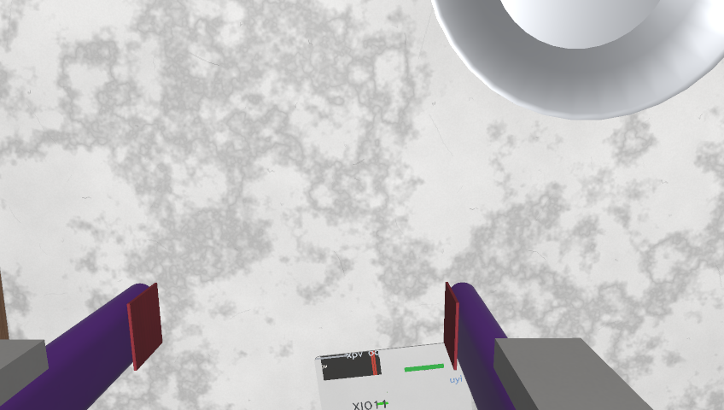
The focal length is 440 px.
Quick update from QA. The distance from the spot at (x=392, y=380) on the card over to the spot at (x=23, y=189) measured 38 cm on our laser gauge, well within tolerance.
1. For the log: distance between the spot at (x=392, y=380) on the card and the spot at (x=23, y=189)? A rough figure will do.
38 cm
